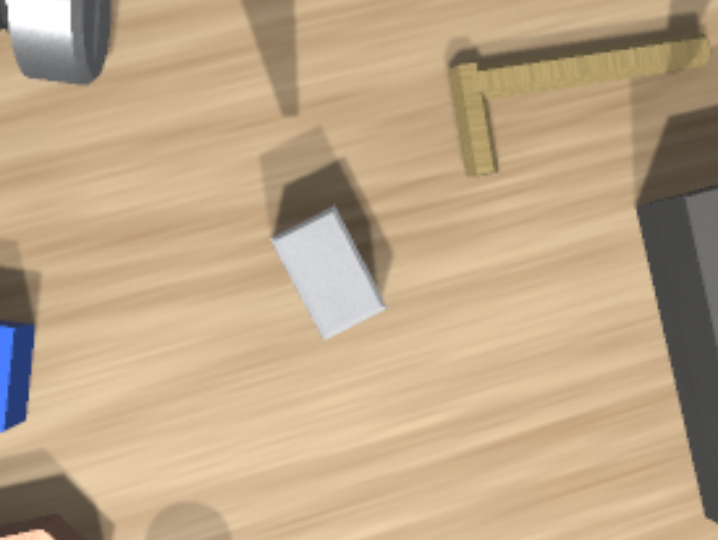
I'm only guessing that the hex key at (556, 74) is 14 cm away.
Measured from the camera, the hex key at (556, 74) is 26 cm away.
